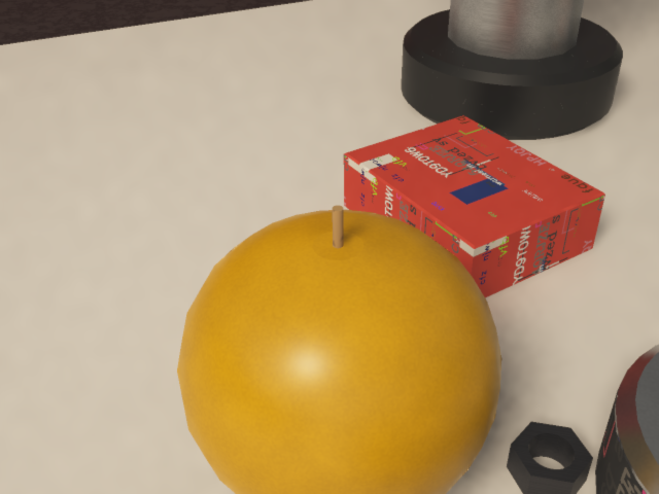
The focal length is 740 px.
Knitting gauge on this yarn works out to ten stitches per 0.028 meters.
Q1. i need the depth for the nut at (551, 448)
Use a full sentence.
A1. The nut at (551, 448) is at a depth of 0.212 meters.

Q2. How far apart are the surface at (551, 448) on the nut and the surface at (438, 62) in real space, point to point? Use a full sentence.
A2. A string stretched from the surface at (551, 448) on the nut to the surface at (438, 62) would measure 0.222 meters.

